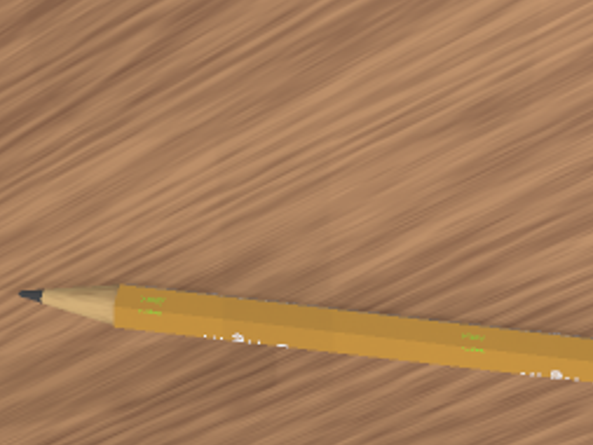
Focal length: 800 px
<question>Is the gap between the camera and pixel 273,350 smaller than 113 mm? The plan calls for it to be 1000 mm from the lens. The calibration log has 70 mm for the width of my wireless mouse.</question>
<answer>Nope</answer>
